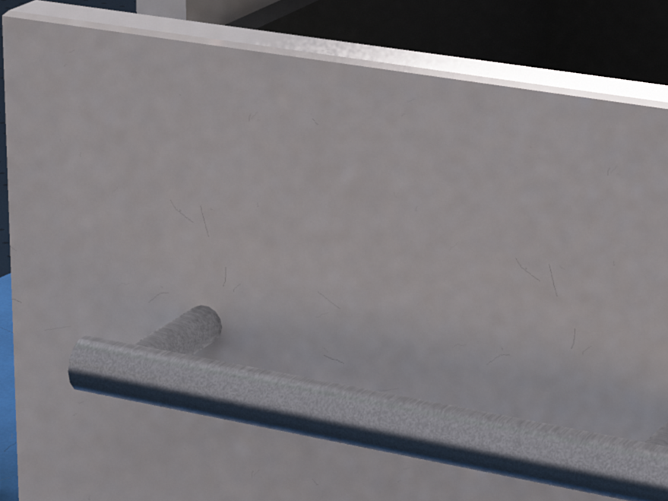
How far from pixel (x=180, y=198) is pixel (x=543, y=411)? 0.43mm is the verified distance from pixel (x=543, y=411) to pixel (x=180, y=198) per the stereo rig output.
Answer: Roughly 86mm. The 0.43mm figure must have the wrong number or unit.
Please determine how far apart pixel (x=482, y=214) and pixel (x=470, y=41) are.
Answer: About 228mm.
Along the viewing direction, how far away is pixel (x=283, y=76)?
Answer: That's 566mm.
